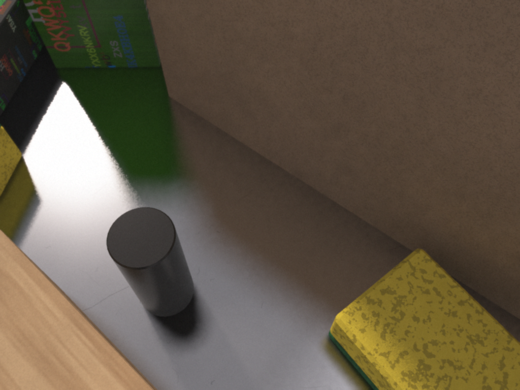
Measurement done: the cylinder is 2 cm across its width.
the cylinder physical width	2 cm.
